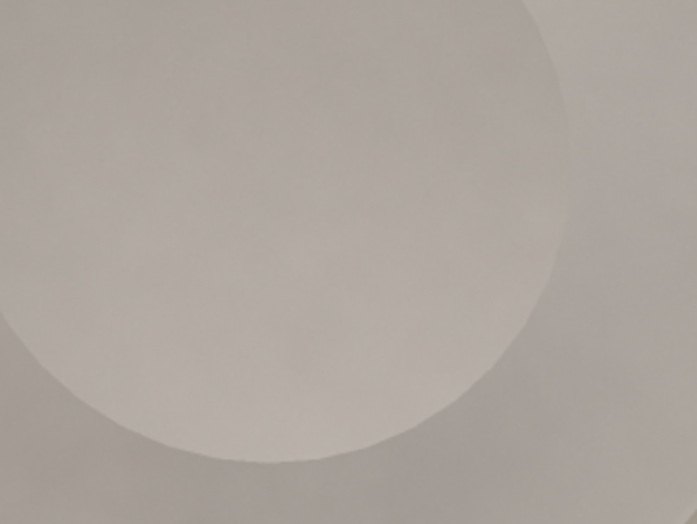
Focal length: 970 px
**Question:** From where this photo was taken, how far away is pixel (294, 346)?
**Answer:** about 231 millimeters

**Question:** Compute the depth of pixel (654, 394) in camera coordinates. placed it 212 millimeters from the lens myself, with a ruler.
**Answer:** 212 millimeters

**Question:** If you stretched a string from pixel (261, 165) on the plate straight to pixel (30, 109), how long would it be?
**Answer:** about 51 millimeters

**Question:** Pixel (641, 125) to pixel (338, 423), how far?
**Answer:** about 95 millimeters

